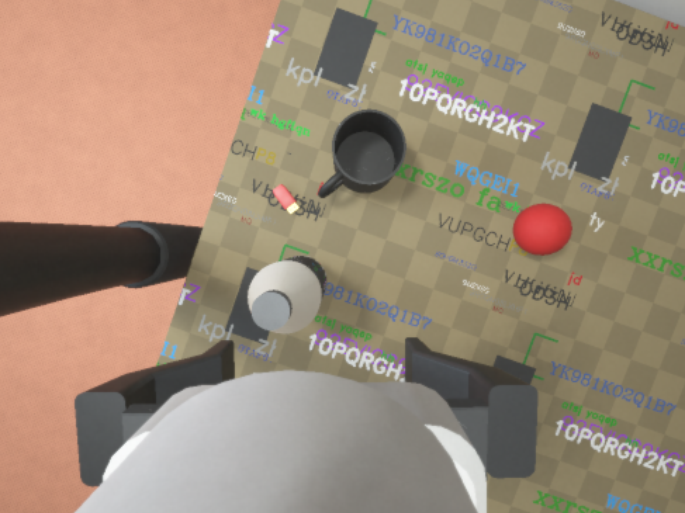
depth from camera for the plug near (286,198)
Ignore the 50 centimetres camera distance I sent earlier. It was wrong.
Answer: 47.7 centimetres
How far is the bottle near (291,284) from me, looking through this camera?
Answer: 31.3 centimetres
